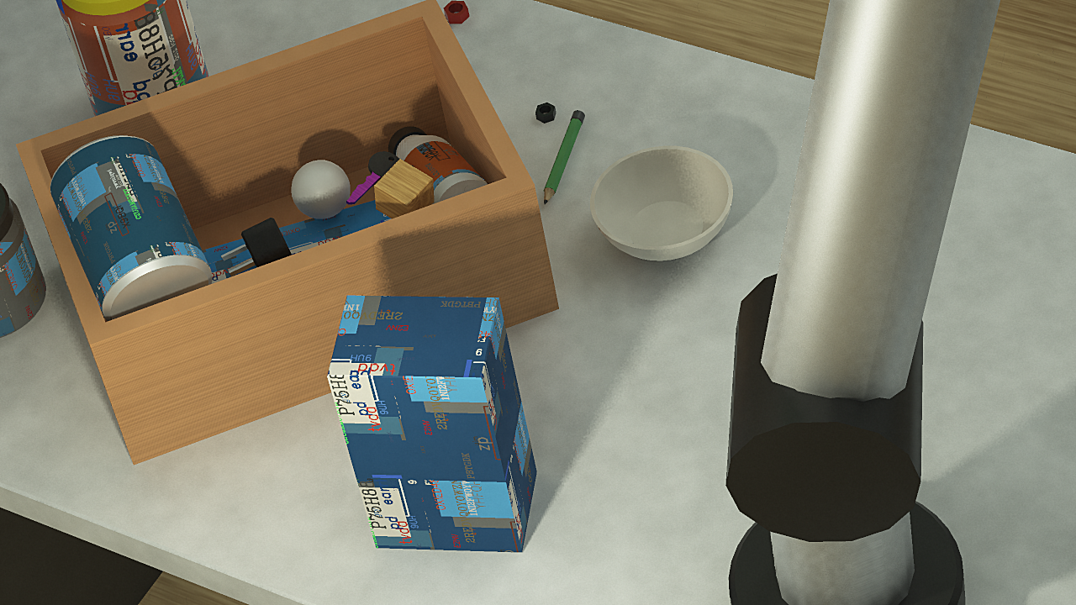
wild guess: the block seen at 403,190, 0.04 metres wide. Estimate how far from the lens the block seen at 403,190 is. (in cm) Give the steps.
Physical span ≈ 3.7 cm
Opposite edges: (385, 213), (423, 173)
Span in pixels = √((423 - 385)² + (213 - 173)²) = 55 px
Focal length ≈ 3220 px
Depth = focal length · physical span / span in pixels = 3220 · 3.7 / 55 = 216.6 cm
